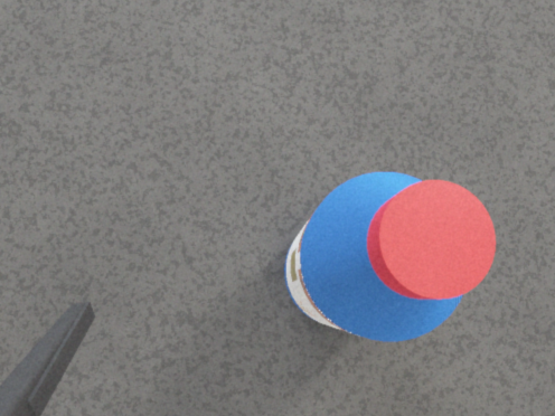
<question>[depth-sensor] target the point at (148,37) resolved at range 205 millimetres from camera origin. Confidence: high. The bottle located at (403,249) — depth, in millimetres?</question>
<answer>86 millimetres.</answer>
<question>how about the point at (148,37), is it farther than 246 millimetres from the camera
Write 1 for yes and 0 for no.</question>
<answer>0</answer>
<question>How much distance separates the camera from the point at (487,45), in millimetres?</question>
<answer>Depth: 213 millimetres.</answer>
